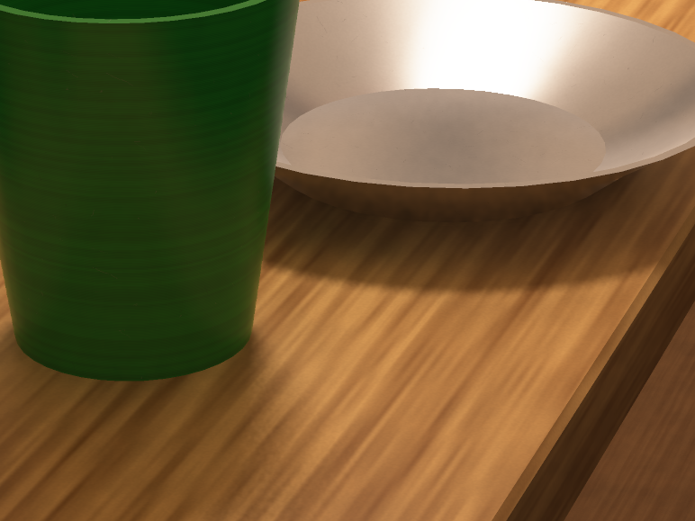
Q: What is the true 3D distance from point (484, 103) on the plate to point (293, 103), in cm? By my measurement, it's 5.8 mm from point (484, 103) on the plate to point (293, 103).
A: About 5.8 centimeters, going by the photo. Is 5.8 mm a typo?
